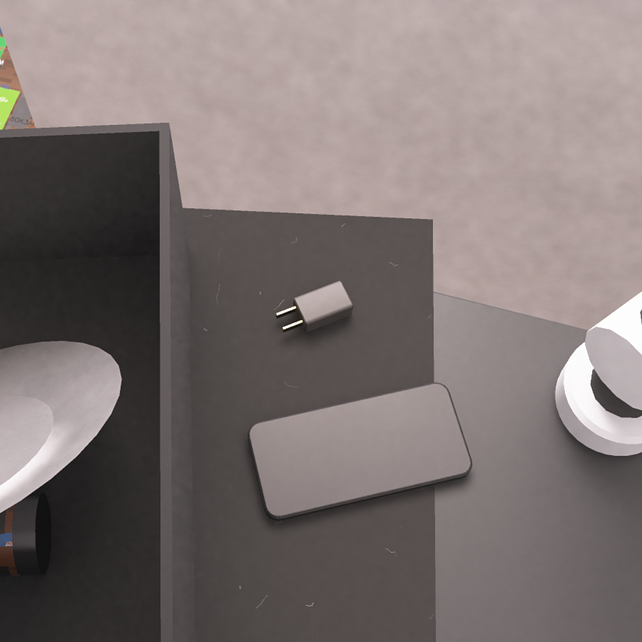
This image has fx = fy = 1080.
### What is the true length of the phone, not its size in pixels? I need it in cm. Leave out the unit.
15.2

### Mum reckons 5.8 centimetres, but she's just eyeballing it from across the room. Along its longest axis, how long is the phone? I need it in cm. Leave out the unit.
15.2

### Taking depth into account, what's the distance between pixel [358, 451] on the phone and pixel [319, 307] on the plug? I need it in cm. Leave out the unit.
11.4

